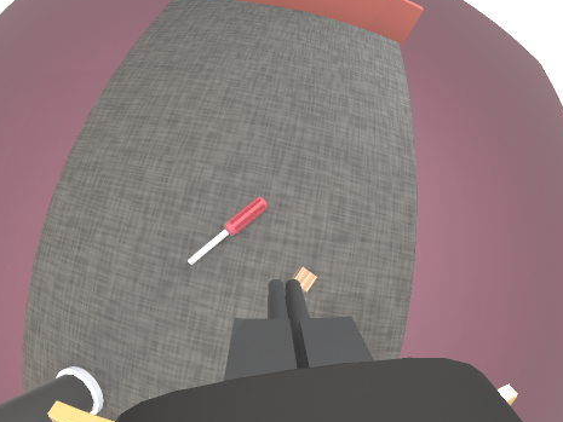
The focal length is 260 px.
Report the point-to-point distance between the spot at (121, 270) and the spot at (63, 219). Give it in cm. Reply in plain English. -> Around 15 cm.
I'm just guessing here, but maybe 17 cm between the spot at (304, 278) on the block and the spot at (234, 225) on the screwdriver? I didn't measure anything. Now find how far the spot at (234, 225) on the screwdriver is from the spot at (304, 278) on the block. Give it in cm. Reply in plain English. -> About 12 cm apart.
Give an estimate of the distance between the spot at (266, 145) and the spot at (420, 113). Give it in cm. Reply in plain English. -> It's about 134 cm.
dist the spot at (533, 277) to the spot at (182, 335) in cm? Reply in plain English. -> It's about 213 cm.
